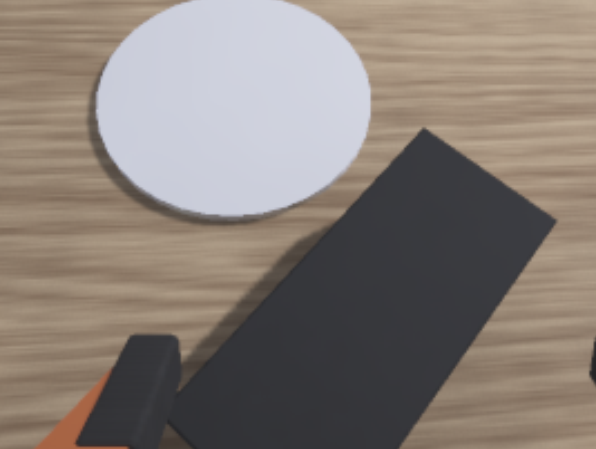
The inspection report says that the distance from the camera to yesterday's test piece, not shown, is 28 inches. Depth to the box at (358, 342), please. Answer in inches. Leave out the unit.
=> 5.8
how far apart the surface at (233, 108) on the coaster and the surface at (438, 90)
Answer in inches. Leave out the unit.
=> 3.2
